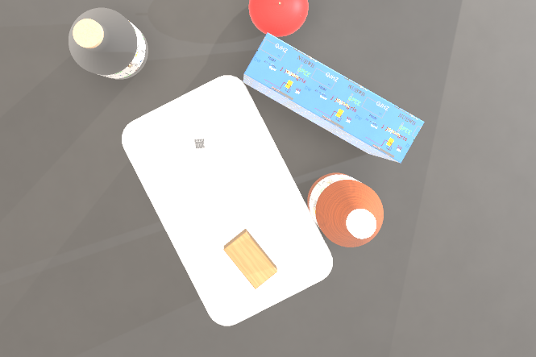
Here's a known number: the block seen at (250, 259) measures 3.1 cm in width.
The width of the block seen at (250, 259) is 3.1 cm.
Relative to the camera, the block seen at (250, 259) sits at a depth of 111.8 cm.
